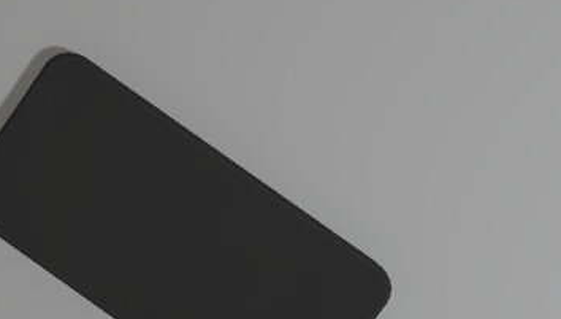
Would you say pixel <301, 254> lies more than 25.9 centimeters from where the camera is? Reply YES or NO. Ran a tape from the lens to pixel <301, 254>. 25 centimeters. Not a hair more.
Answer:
NO
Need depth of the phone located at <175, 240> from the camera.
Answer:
about 24.4 centimeters
